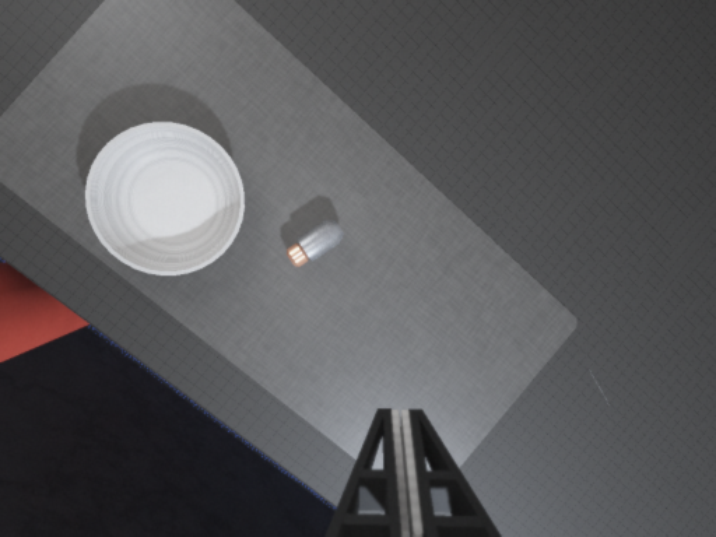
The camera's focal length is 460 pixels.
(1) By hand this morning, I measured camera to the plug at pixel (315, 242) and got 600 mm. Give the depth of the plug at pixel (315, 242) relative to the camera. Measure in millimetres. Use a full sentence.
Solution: The depth of the plug at pixel (315, 242) is 600 mm.
